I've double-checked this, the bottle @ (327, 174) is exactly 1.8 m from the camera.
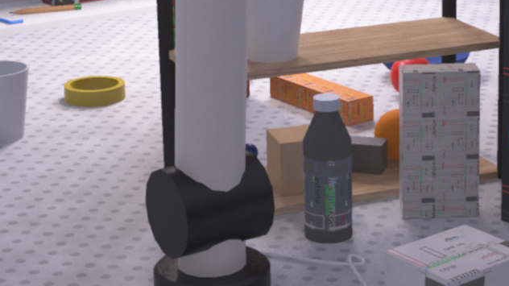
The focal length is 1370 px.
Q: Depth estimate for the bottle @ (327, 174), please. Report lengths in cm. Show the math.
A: Depth = 180.0 cm (given)
So the depth is 180.0 cm.
